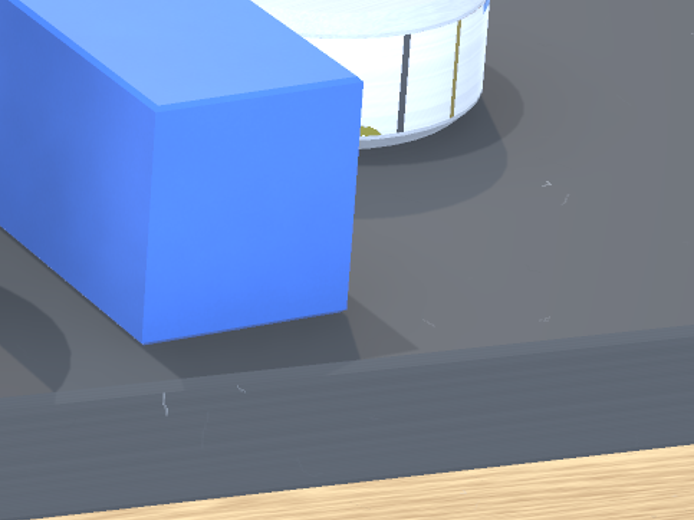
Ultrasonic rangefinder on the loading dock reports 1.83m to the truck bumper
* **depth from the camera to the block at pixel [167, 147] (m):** 1.29
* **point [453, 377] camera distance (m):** 1.31
